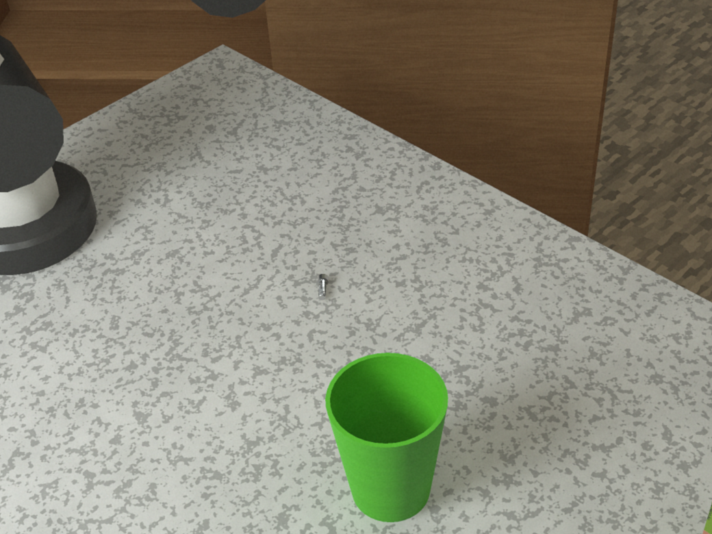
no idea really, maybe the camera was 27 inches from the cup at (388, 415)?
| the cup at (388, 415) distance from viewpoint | 29 inches |
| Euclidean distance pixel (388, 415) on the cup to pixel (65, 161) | 19 inches |
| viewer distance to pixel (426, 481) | 28 inches |
